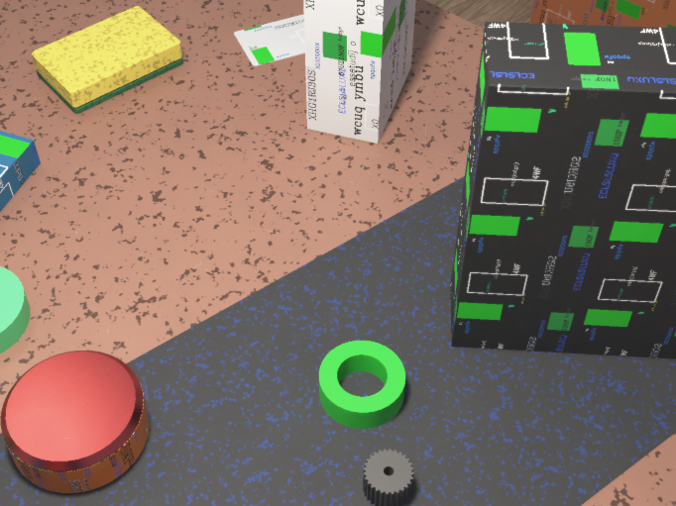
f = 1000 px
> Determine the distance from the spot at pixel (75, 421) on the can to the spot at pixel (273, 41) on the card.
42.9 cm.
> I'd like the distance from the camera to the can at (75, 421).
58.8 cm.
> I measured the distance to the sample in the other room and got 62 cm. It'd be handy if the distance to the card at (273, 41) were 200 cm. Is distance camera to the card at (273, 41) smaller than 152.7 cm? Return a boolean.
True
